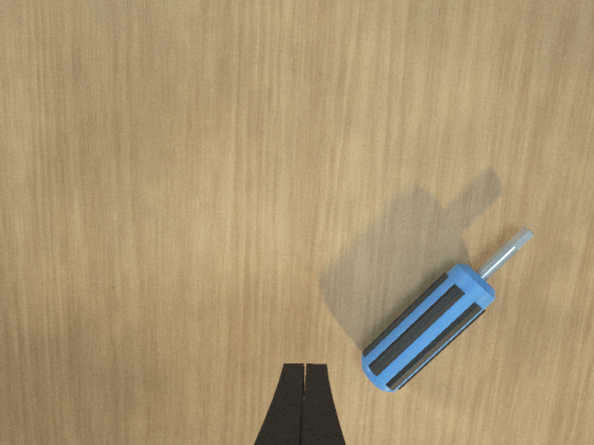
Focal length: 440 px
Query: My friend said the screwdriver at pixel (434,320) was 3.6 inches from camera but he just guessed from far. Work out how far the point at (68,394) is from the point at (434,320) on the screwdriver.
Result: 8.2 inches
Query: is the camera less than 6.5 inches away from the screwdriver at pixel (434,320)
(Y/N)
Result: N
